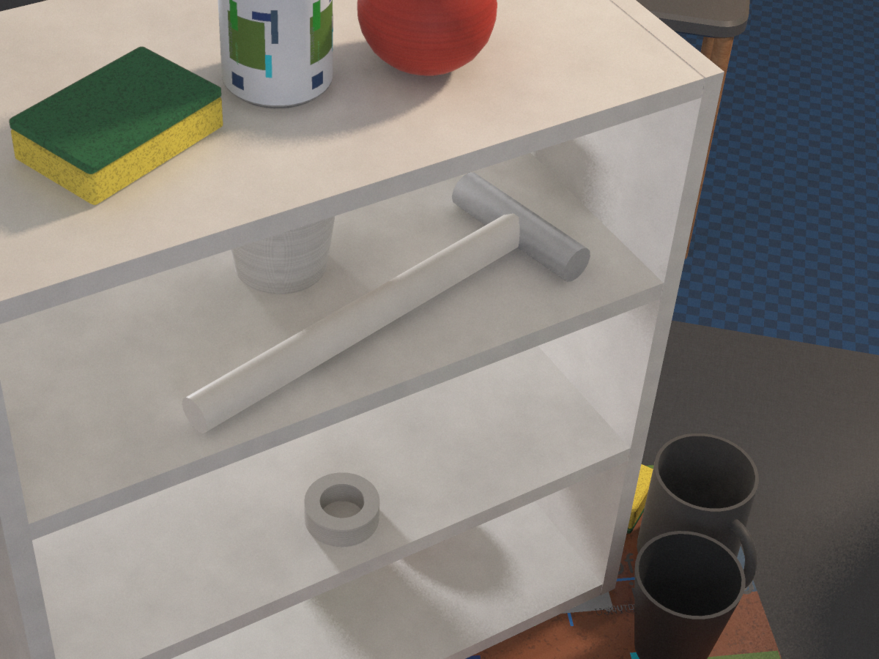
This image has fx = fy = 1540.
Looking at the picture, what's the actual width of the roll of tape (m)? Approx. 0.053 metres
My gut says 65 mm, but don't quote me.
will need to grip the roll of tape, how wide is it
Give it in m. Approx. 0.053 metres
